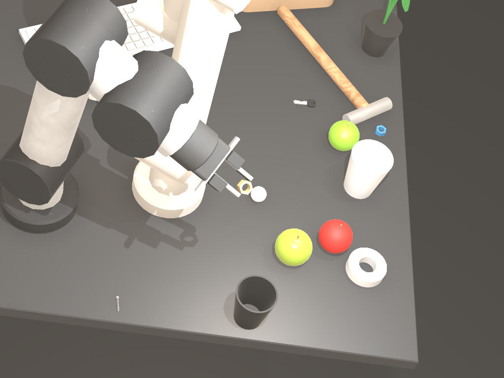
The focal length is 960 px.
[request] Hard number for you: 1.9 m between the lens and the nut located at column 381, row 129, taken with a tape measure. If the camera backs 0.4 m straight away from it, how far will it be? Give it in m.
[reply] 2.3 m
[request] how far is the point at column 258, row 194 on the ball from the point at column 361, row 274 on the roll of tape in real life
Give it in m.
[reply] Approximately 0.2 m
